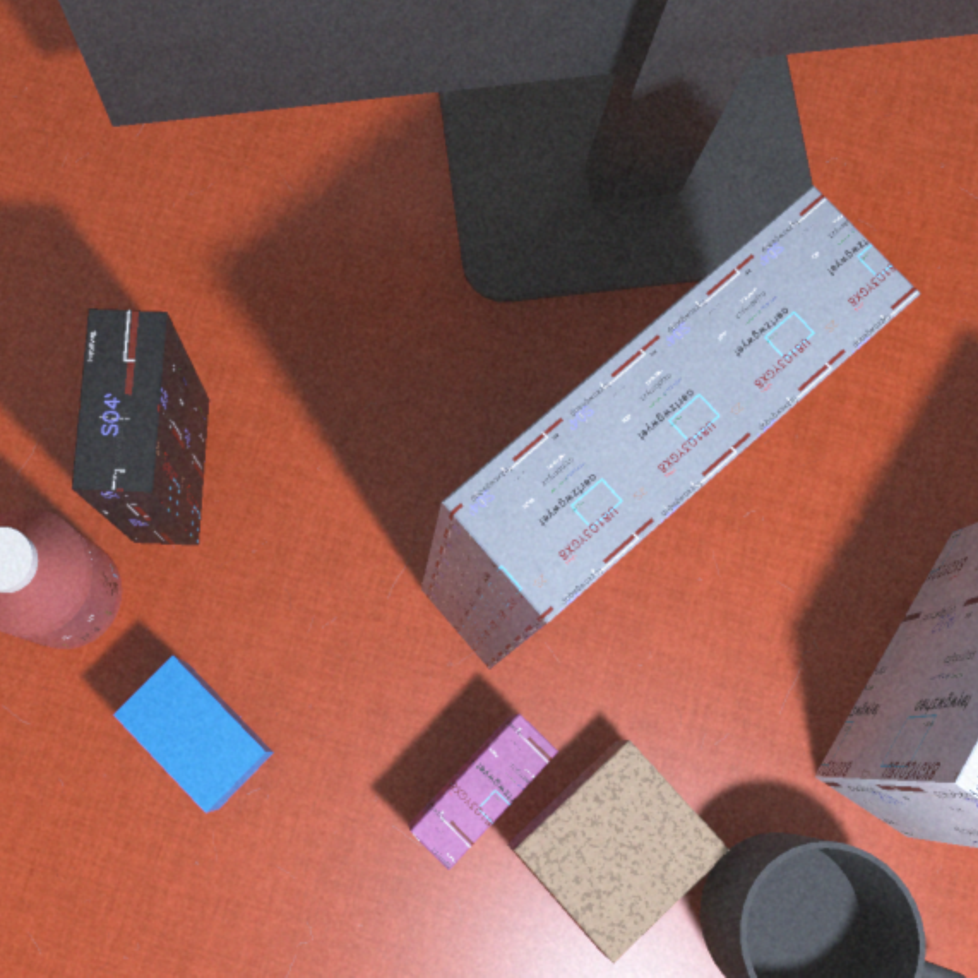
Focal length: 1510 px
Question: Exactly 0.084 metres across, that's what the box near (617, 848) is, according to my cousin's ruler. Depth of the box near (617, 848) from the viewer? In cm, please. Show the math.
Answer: Physical size ≈ 8.4 cm (from the question)
Edges: (560, 904), (676, 793)
Apparent size = √((676 - 560)² + (904 - 793)²) = 161 px
Depth = focal length × physical size / apparent size = 1510 × 8.4 / 161 = 78.8 cm
